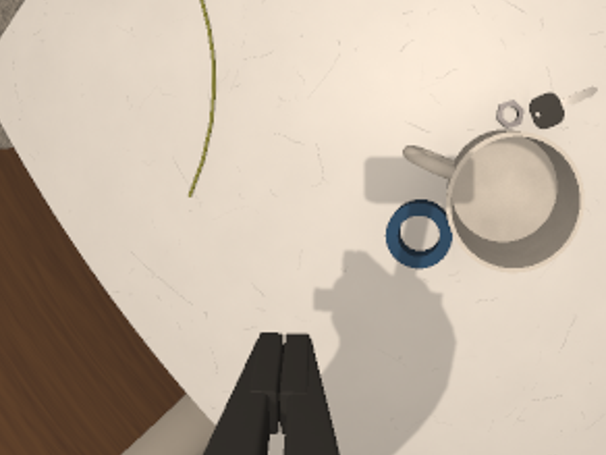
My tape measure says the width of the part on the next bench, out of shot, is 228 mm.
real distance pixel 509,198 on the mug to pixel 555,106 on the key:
78 mm.
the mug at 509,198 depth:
358 mm.
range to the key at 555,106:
334 mm.
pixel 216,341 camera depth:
465 mm.
